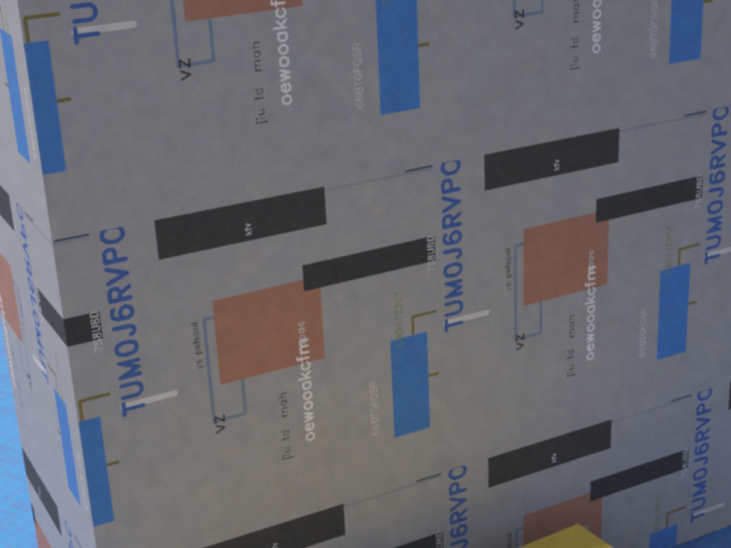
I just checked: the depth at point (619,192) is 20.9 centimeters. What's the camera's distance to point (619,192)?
20.9 centimeters
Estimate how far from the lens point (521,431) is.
21.5 centimeters
